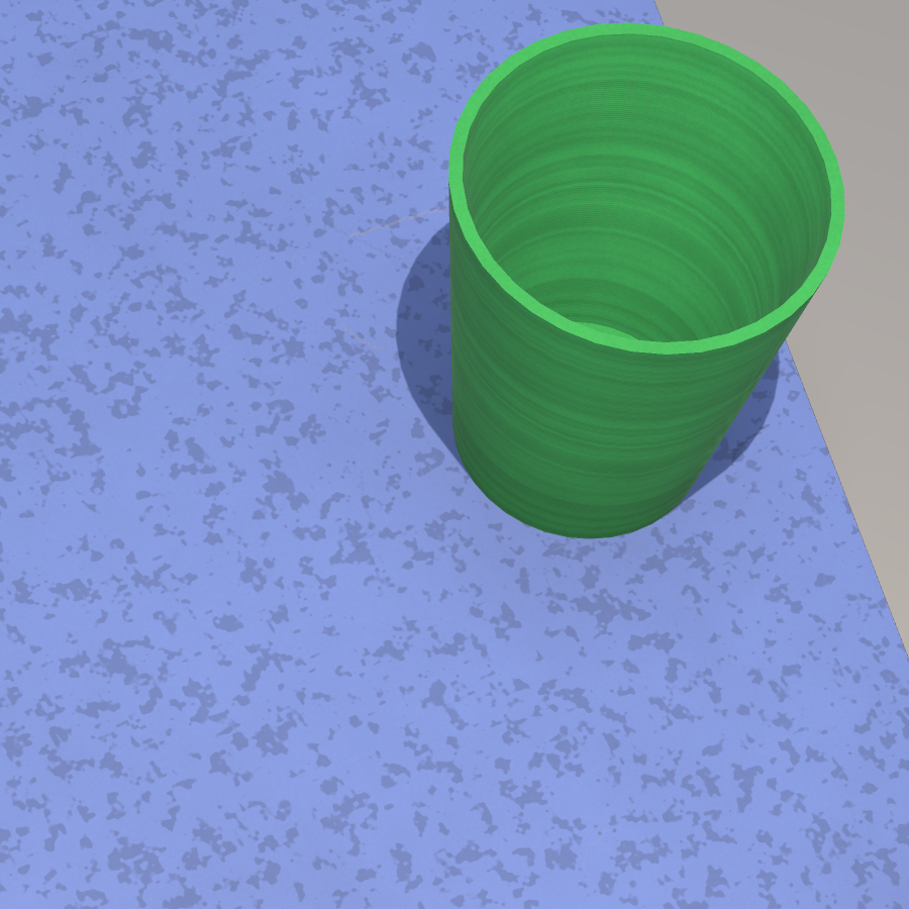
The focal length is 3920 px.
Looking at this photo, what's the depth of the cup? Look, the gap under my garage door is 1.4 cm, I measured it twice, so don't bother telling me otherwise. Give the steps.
Physical size ~ 8.2 cm
Edge pixels: (451, 283), (824, 277)
Size in the image = sqrt((824 - 451)**2 + (283 - 277)**2) = 373 px
Distance from the camera = focal length * physical size / size in the image = 3920 * 8.2 / 373 = 86.2 cm
